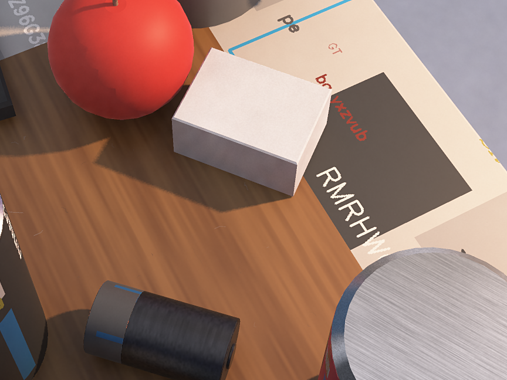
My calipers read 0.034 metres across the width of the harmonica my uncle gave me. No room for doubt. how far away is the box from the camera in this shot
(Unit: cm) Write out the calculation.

Actual size ≈ 6.8 cm
Edges: (184, 95), (316, 144)
Size in pixels = √((316 - 184)² + (144 - 95)²) = 141 px
Focal length ≈ 1040 px
Depth = focal length · actual size / size in pixels = 1040 · 6.8 / 141 = 50.2 cm
